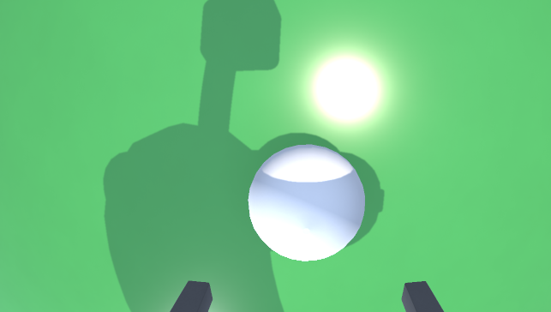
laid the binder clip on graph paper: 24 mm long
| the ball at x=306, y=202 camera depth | 141 mm |
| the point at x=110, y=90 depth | 203 mm |
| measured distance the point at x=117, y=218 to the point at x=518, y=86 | 330 mm |
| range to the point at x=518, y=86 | 169 mm |
